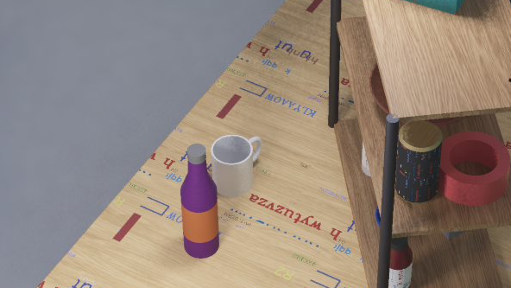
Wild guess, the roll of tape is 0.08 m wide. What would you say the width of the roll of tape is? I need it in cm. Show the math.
Depth ≈ 253.2 cm
Edge pixels: (440, 165), (508, 171)
Size in the image = sqrt((508 - 440)^2 + (171 - 165)^2) = 68 px
Focal length ≈ 1660 px
Real size = depth * size in the image / focal length = 253.2 * 68 / 1660 = 10.4 cm
